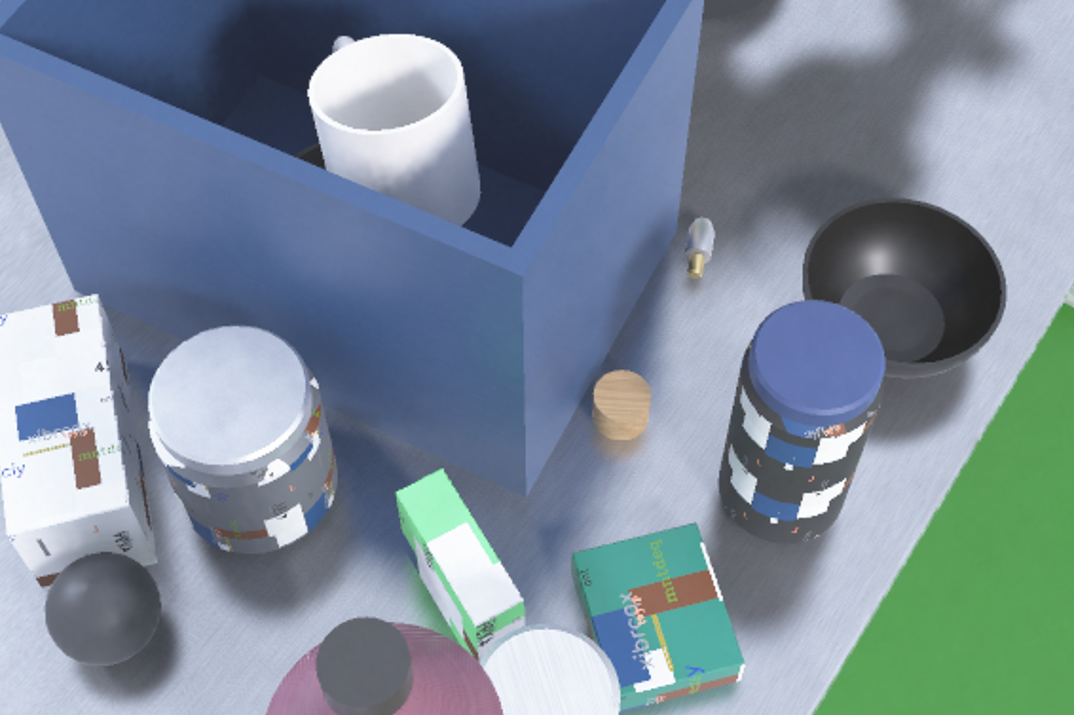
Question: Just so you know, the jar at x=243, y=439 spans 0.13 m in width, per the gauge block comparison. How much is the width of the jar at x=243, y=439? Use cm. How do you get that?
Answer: True size ≈ 13.0 cm (your figure)
There's nothing to calculate: the width is 13.0 cm.
